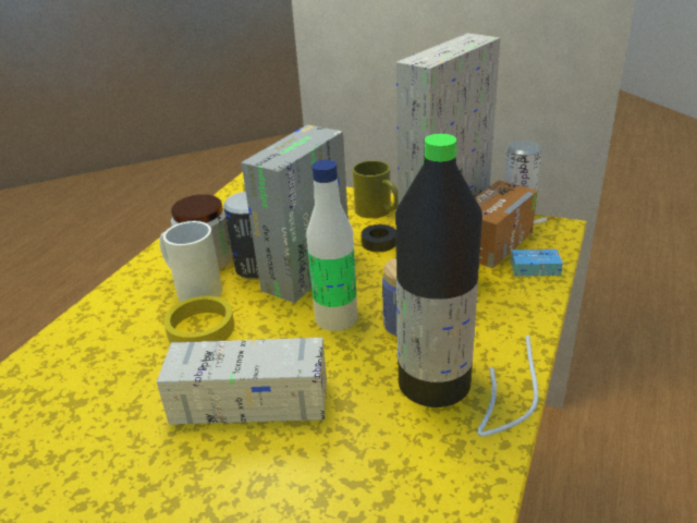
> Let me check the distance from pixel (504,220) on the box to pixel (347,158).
The distance is about 68.2cm.
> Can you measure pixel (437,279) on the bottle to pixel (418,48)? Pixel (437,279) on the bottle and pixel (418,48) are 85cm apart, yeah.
I get 85cm.
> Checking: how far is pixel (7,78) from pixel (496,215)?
268cm
